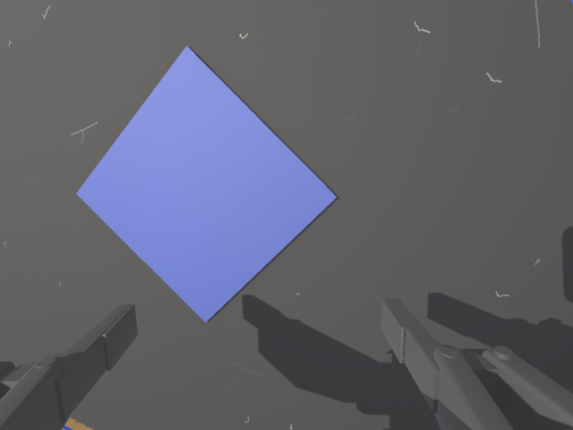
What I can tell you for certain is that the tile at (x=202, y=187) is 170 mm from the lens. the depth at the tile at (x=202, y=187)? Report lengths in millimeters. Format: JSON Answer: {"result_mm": 170}
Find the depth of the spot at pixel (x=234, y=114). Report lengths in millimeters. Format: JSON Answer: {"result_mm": 160}
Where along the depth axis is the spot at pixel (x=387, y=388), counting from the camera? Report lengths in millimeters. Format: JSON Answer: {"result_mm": 175}
